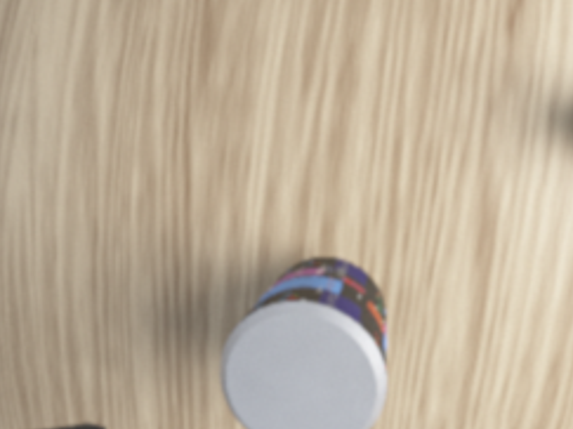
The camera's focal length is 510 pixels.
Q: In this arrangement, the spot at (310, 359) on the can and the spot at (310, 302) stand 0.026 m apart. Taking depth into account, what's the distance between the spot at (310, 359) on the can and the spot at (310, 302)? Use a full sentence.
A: The spot at (310, 359) on the can and the spot at (310, 302) are 0.026 m apart.
